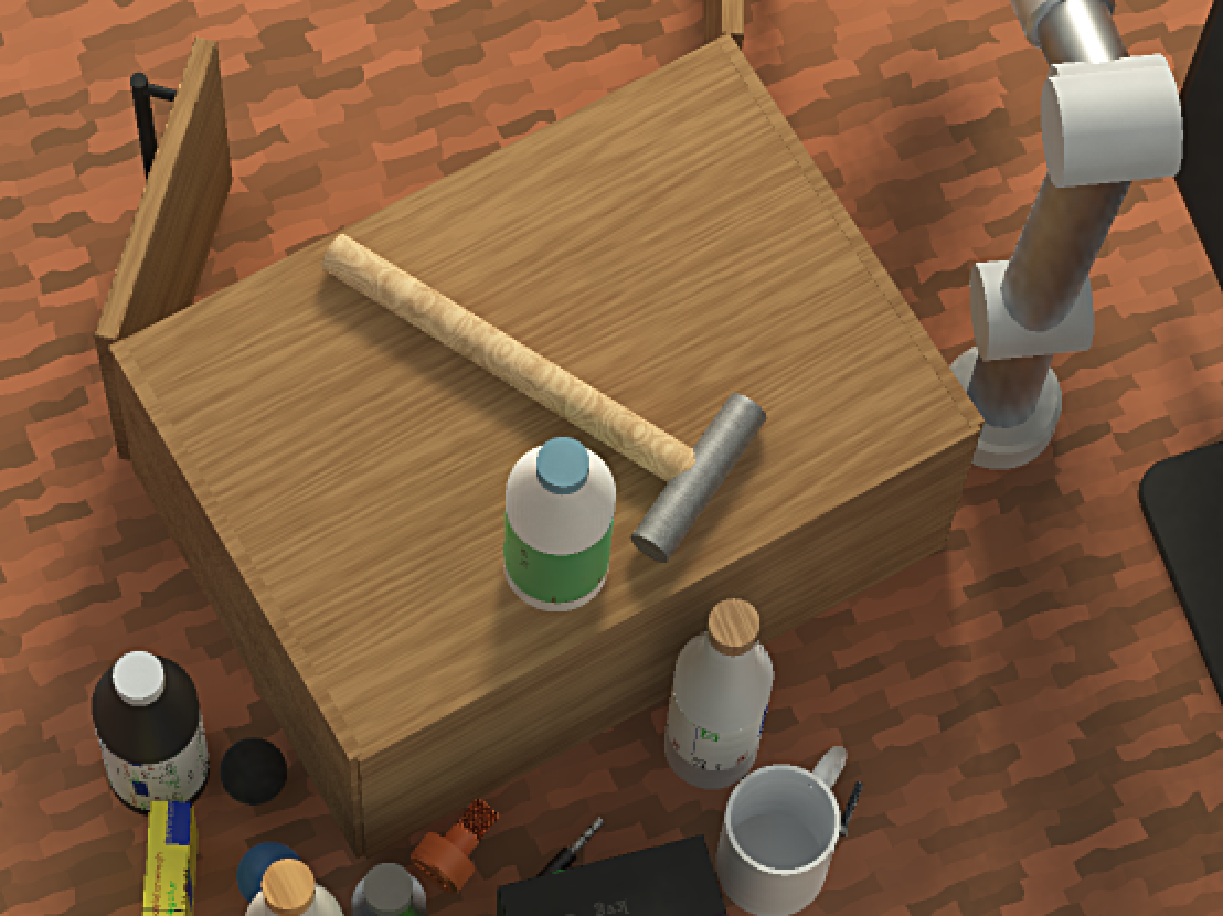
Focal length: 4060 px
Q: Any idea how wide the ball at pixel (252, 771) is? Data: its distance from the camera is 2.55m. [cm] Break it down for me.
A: Distance = 255.0 cm (from the question)
Edges: (219, 771), (285, 771)
Size in pixels = 285 - 219 = 66 px
True size = distance · size in pixels / focal length = 255.0 · 66 / 4060 = 4.1 cm
